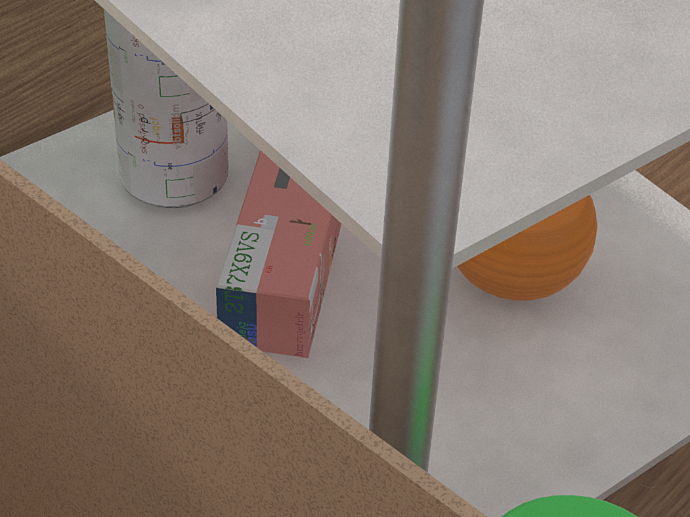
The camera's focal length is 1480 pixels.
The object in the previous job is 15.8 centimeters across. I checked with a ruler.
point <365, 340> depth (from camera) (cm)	65.2
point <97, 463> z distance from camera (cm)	45.5
